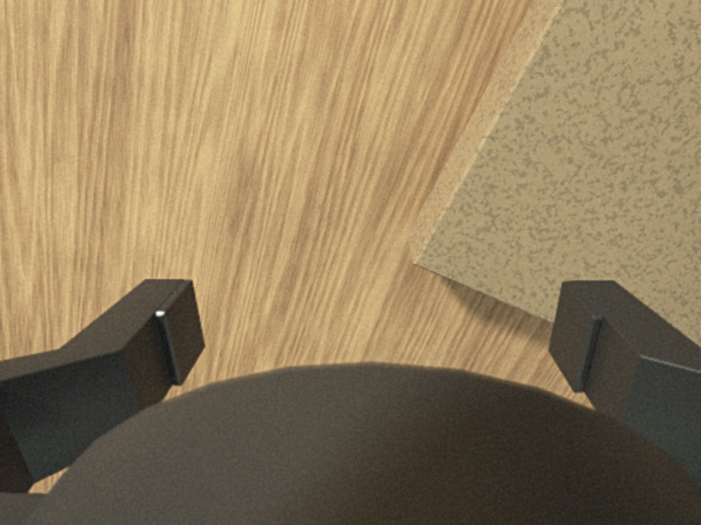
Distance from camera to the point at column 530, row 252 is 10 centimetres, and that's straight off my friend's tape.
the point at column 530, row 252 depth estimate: 10 centimetres.
